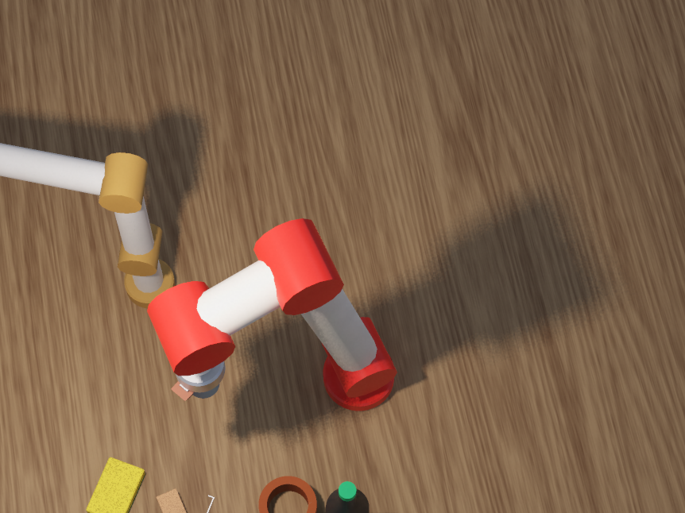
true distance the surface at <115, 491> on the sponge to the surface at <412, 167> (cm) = 88
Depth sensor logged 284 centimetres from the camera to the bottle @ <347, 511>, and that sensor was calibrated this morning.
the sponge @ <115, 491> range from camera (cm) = 307
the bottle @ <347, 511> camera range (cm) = 284
